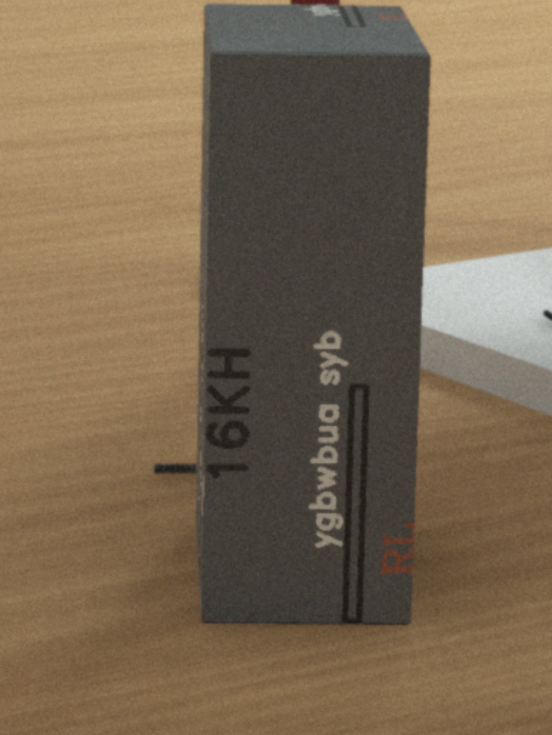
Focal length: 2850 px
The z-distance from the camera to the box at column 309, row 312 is 80.5 centimeters.
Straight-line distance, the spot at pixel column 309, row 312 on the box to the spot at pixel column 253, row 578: 8.1 centimeters.
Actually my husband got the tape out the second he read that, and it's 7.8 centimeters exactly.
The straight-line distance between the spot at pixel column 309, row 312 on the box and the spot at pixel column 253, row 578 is 7.8 centimeters.
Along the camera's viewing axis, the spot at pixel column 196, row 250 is 124.2 centimeters out.
